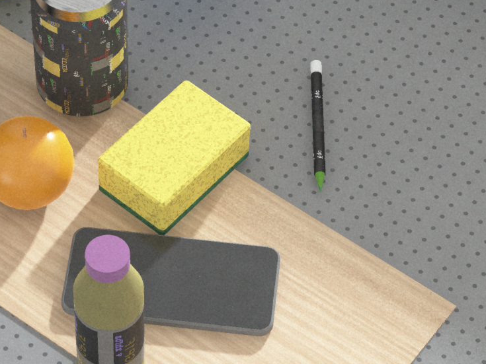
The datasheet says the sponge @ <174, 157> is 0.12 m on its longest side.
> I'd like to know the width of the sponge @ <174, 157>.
0.08 m wide.
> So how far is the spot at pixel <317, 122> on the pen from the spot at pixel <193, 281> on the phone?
I get 0.19 m.
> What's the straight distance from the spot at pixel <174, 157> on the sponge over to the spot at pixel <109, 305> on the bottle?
0.21 m
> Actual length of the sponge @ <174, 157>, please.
That's given as 0.12 m.
